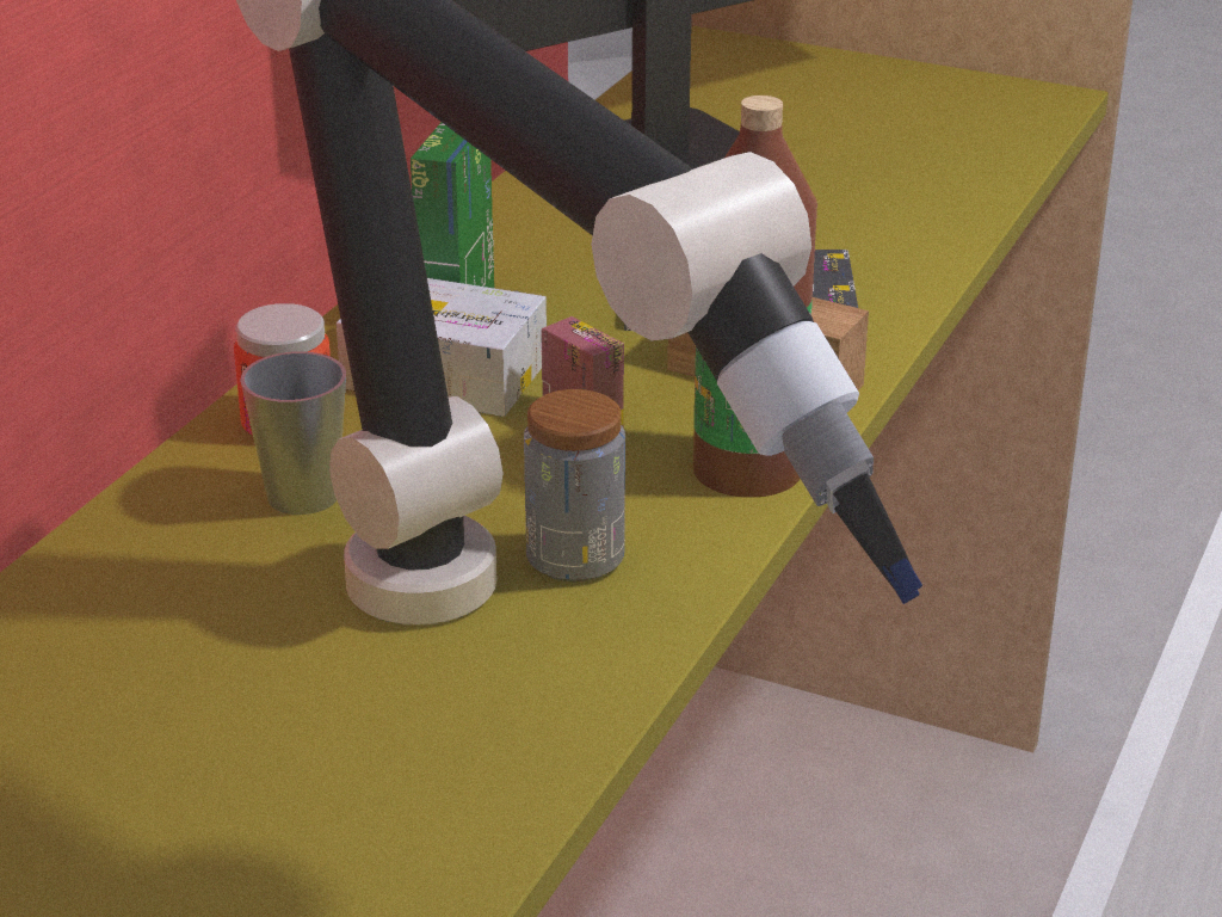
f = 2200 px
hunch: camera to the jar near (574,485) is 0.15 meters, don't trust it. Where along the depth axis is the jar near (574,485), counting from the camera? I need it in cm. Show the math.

Actual size ≈ 7.2 cm
Edge pixels: (525, 485), (624, 485)
Size in pixels = 624 - 525 = 99 px
Distance from the camera = focal length · actual size / size in pixels = 2200 · 7.2 / 99 = 160.0 cm
